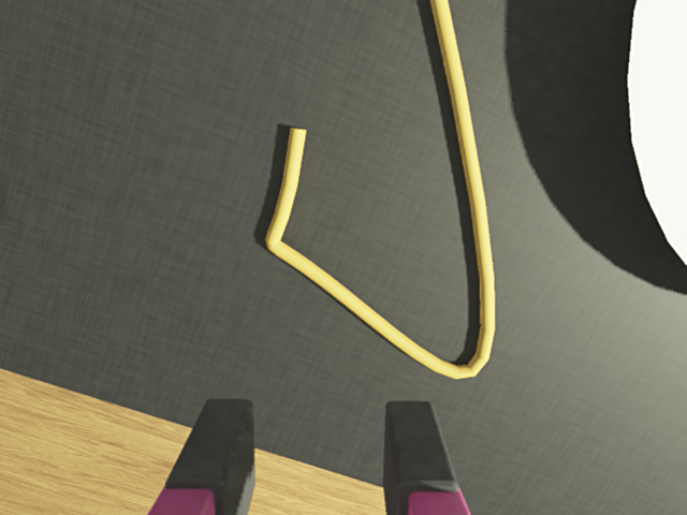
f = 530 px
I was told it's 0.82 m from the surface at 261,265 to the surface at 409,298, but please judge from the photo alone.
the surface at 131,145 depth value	0.18 m
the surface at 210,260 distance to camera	0.19 m
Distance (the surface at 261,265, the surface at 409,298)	0.06 m
